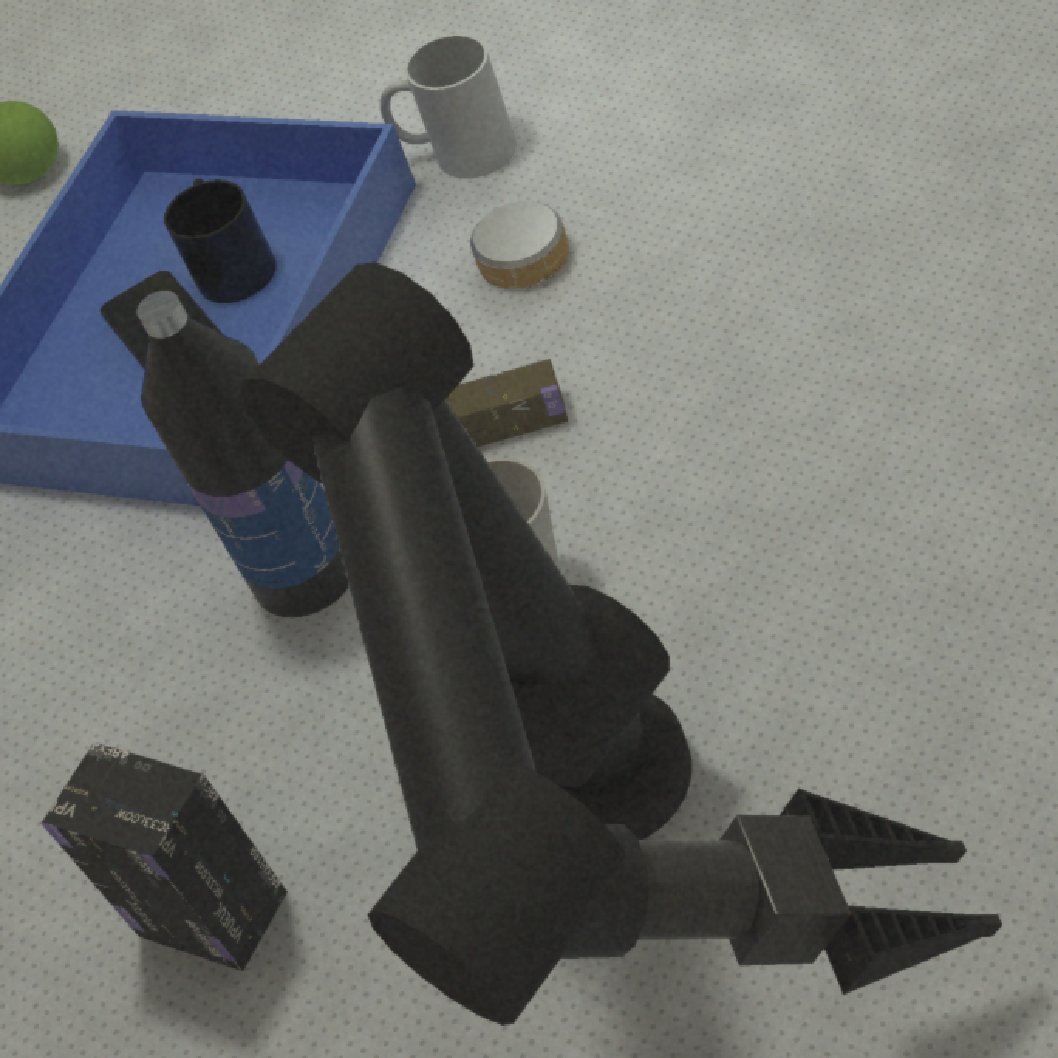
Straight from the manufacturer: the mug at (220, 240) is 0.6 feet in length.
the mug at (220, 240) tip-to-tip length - 0.6 feet.
